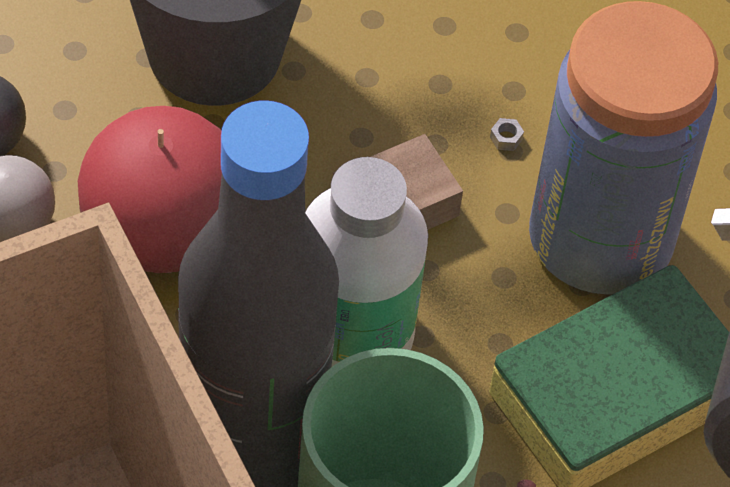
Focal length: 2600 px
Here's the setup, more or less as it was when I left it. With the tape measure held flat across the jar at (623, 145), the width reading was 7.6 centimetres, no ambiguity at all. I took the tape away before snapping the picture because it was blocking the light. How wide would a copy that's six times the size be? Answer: 45.6 centimetres
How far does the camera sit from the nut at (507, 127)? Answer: 142 centimetres
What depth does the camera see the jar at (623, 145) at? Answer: 125 centimetres
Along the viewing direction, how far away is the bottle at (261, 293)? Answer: 113.3 centimetres
